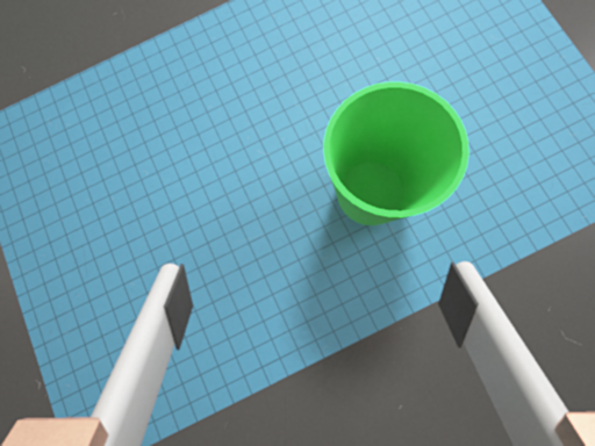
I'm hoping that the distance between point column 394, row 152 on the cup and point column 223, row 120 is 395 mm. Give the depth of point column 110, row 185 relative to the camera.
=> 289 mm.
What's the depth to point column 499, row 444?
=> 237 mm.
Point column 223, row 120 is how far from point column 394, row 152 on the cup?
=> 142 mm.
